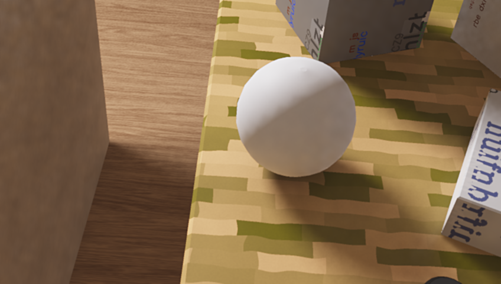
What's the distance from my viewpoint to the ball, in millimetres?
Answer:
roughly 283 mm
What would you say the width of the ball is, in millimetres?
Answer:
roughly 54 mm
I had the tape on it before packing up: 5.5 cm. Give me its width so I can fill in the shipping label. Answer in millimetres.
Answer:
55 mm
